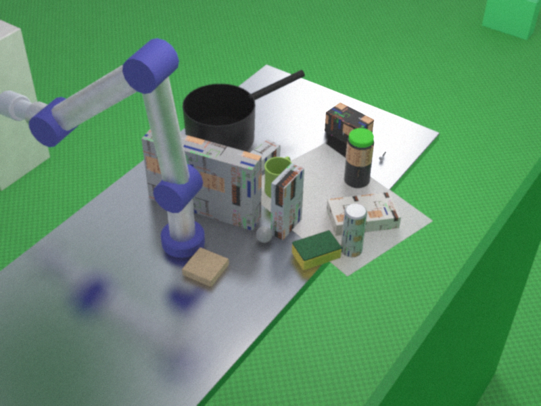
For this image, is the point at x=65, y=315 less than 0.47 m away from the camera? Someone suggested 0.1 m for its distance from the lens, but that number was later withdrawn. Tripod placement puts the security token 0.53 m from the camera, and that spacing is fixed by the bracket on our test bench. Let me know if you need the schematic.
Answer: no
